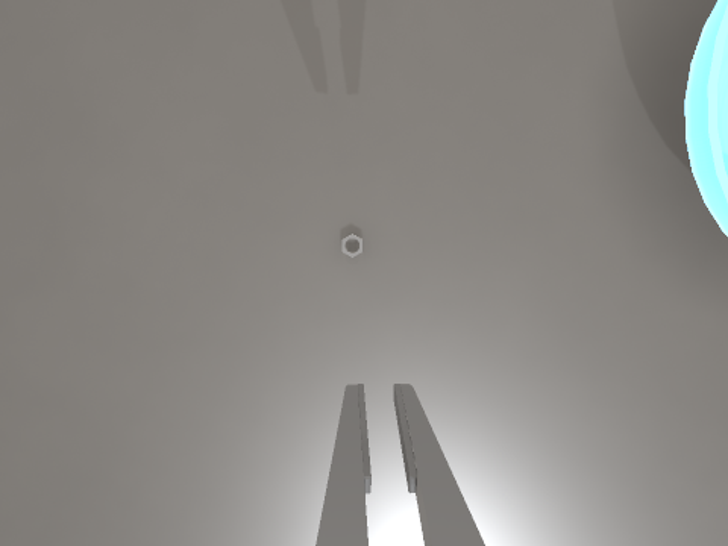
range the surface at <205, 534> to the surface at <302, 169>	19.3 centimeters
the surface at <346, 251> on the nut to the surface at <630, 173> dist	13.2 centimeters
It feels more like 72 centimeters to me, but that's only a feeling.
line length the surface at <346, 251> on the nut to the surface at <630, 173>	13.2 centimeters
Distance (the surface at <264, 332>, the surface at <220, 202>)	6.6 centimeters
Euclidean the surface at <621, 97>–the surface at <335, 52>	12.9 centimeters
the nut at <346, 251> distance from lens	24.7 centimeters
